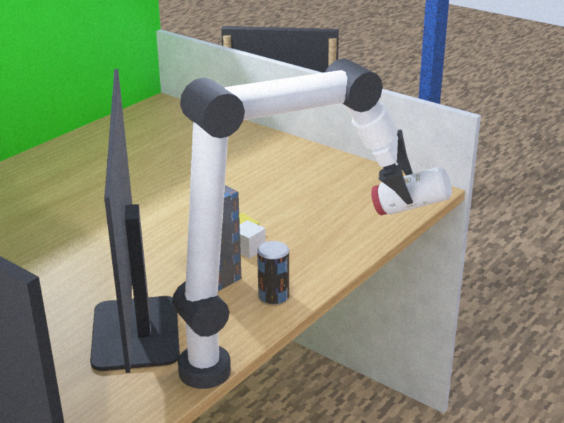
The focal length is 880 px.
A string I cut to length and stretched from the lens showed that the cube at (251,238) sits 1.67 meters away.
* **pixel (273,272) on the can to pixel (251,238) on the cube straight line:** 0.17 meters
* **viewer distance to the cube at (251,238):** 1.67 meters
